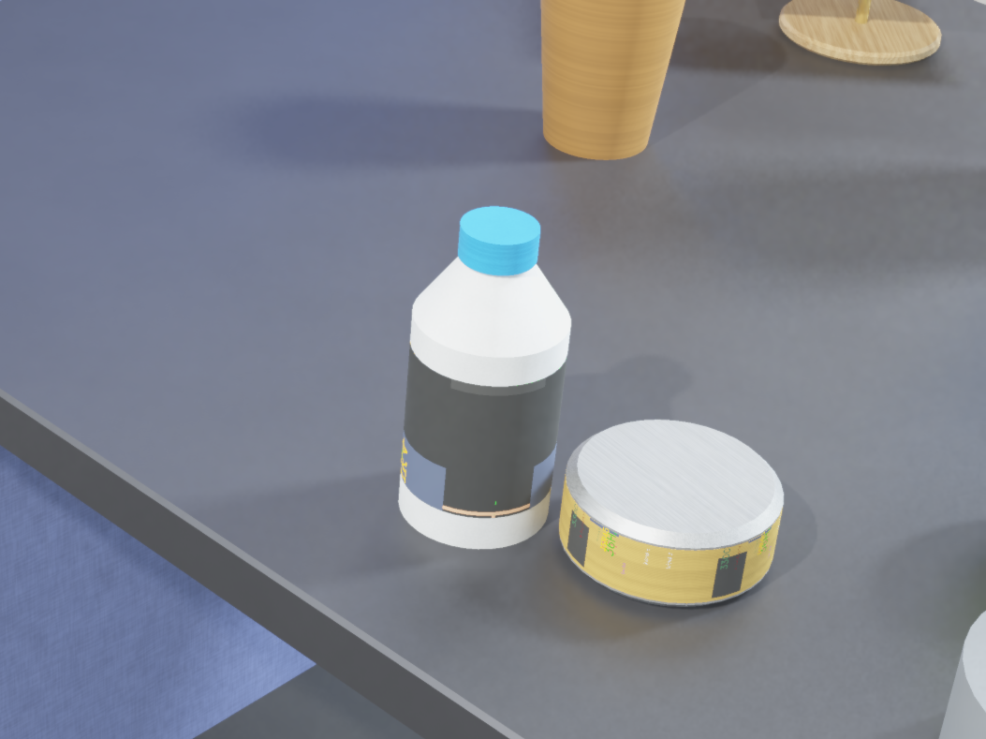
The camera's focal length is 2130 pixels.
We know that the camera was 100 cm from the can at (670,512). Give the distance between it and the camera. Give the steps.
Distance = 100.0 cm, as given
No estimate is needed, so the answer is 100.0 cm.
